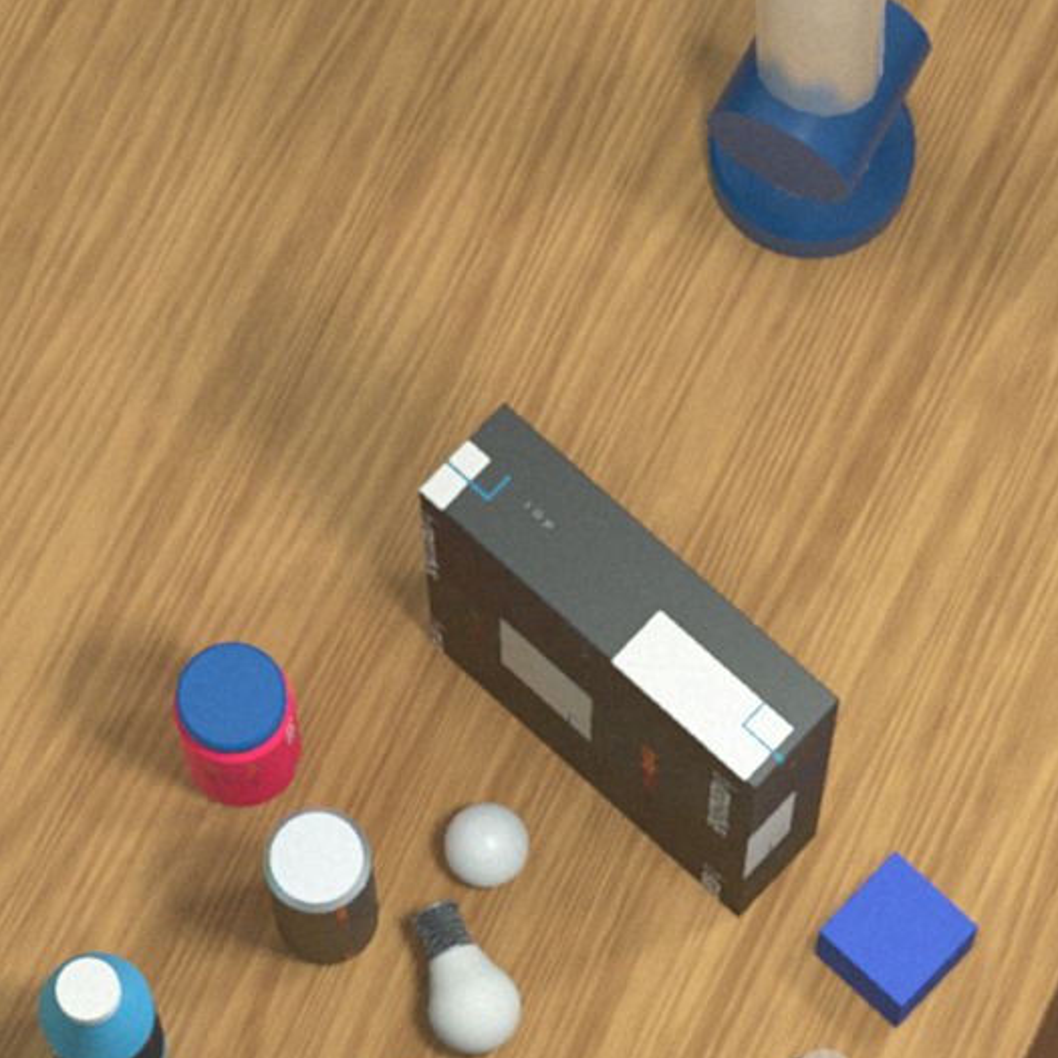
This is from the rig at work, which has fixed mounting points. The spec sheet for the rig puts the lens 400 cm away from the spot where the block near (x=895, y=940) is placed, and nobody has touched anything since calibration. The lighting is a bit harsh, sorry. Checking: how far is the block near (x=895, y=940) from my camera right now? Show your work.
Distance from the camera ≈ 400.0 cm (your figure)
No estimate is needed, so the answer is 400.0 cm.
